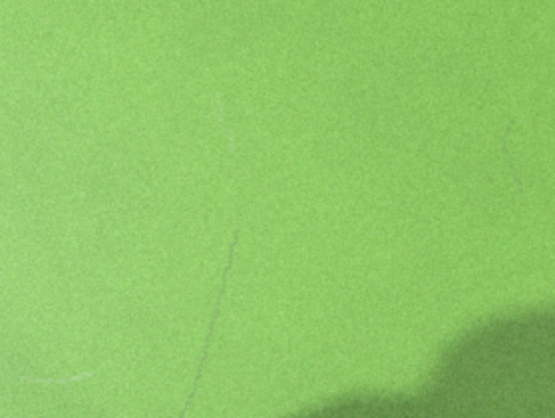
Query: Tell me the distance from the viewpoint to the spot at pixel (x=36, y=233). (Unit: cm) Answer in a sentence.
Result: I'd say 15.1 centimeters.
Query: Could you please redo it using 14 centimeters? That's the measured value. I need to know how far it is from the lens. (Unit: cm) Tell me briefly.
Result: 14 centimeters, as you mentioned.
